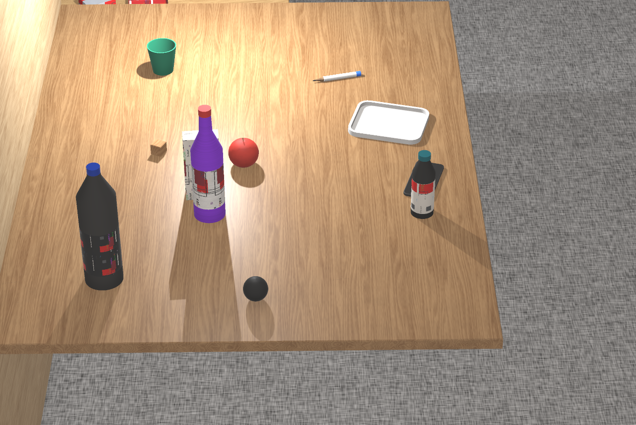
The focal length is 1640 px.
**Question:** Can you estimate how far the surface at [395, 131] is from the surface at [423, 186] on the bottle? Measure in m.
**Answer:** 0.39 m

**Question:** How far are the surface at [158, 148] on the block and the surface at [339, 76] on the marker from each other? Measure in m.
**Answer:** 0.59 m

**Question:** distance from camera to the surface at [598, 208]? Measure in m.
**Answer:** 5.09 m

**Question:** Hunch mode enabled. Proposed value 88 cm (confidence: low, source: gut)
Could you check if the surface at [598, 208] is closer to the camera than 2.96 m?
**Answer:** no

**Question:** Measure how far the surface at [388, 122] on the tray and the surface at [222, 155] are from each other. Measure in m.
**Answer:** 0.6 m

